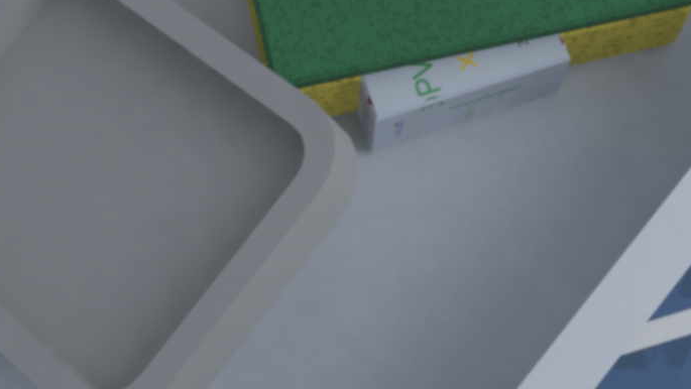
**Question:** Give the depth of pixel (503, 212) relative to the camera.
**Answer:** 515 mm

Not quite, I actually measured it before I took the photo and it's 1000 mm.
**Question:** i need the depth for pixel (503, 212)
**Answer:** 1000 mm

